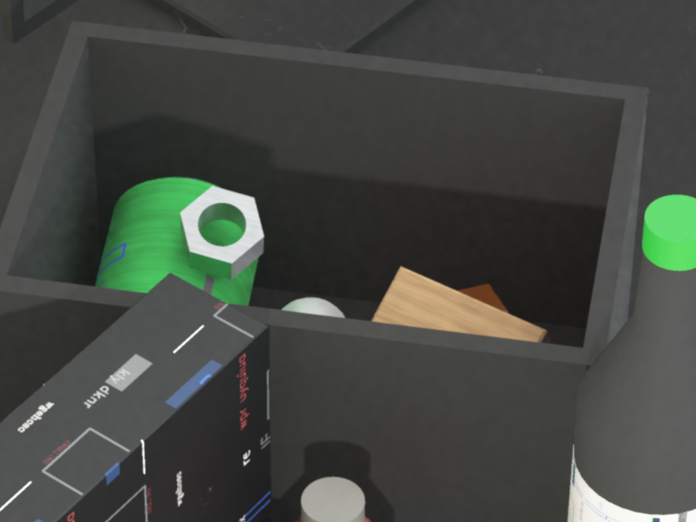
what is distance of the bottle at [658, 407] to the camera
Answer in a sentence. Its depth is about 1.6 meters.
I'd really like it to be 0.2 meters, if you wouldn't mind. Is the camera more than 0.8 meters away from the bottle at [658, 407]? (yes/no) Yes.
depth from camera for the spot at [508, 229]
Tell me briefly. Roughly 1.9 meters from the viewpoint.
